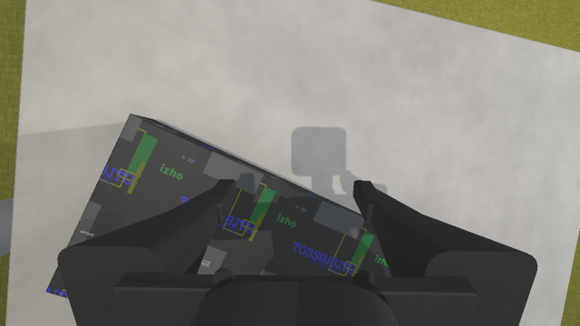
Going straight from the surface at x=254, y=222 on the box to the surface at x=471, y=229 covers 25.5 centimeters.
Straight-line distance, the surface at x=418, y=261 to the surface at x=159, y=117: 23 centimeters.
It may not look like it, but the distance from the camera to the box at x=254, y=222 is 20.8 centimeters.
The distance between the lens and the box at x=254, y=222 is 20.8 centimeters.
